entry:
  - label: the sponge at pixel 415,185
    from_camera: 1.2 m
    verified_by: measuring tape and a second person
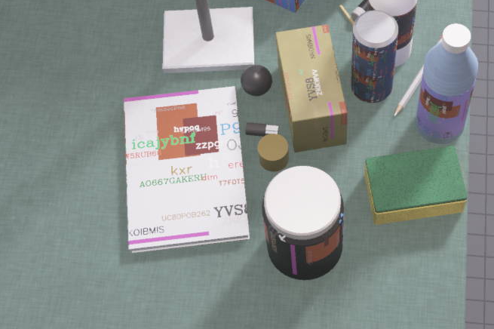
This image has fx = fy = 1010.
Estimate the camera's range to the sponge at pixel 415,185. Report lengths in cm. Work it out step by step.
Depth ~ 120.0 cm (your figure)
So the depth is 120.0 cm.
